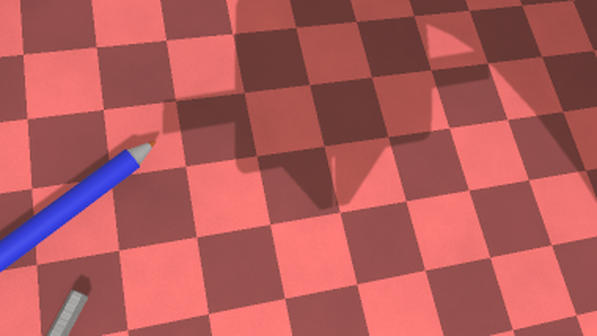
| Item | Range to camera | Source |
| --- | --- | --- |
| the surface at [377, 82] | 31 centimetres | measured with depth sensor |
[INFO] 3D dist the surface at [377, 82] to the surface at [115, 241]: 16 centimetres.
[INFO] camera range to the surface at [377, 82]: 31 centimetres.
